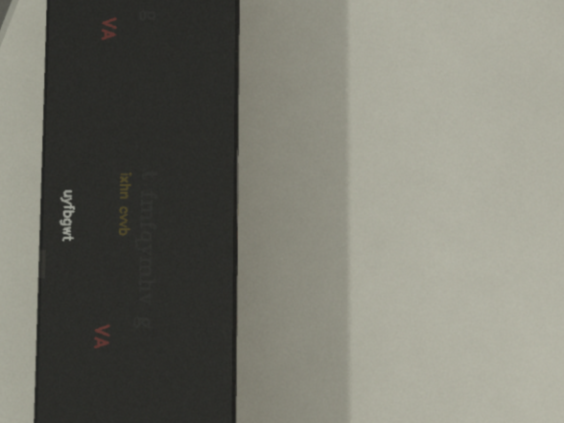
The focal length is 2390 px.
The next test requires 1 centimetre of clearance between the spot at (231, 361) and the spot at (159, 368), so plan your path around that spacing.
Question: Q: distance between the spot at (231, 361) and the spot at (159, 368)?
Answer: approx. 1.5 centimetres

